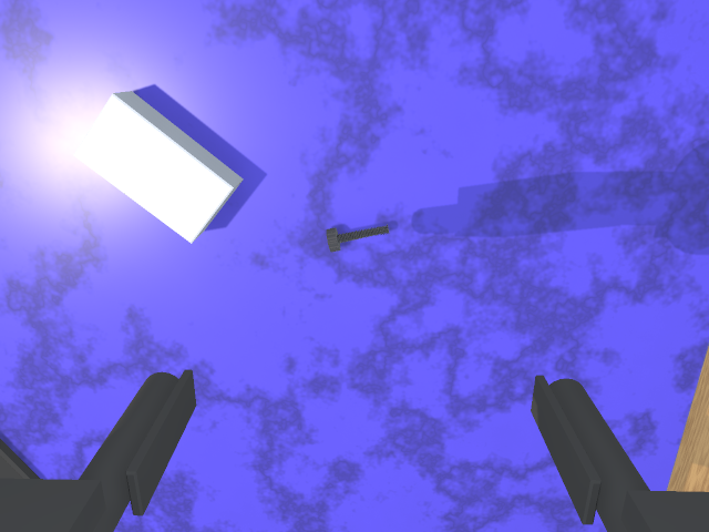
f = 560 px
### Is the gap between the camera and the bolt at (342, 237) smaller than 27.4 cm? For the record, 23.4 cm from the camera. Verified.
Yes

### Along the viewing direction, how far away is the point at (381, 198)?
23.4 cm

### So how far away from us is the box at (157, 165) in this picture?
21.4 cm

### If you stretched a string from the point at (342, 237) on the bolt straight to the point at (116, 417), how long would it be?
14.7 cm

